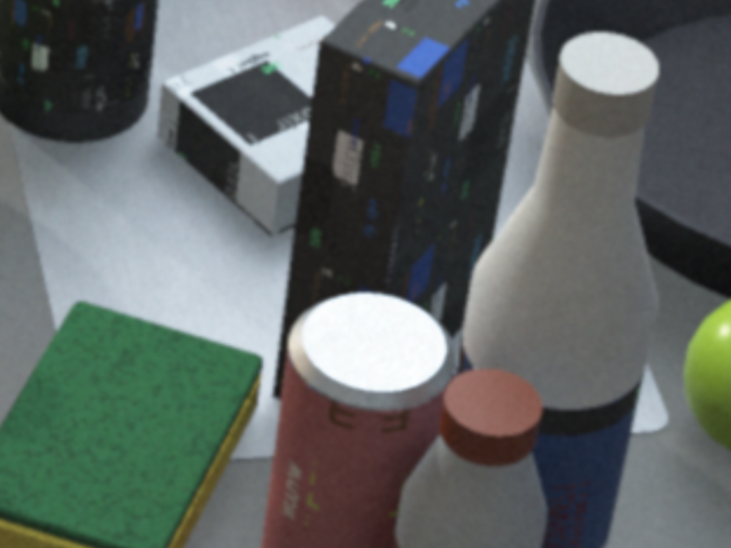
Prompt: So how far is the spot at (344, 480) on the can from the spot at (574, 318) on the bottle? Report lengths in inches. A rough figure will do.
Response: approx 3 inches

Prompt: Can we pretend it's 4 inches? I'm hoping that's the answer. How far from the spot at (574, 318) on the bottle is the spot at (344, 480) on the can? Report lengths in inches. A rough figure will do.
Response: It's about 3 inches.

